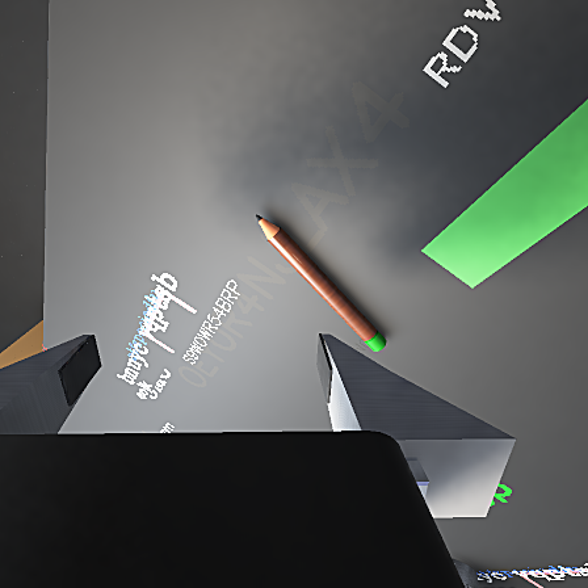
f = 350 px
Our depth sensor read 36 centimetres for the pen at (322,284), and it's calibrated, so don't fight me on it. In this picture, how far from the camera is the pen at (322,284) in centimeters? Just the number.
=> 36
